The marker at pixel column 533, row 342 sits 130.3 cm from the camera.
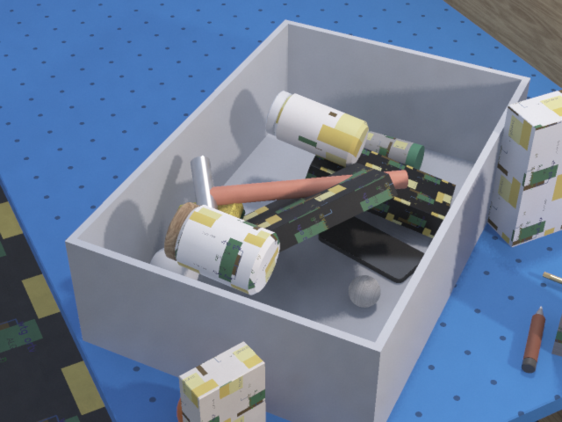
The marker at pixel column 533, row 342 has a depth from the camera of 130.3 cm.
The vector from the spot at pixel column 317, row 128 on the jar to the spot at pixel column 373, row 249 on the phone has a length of 19.5 cm.
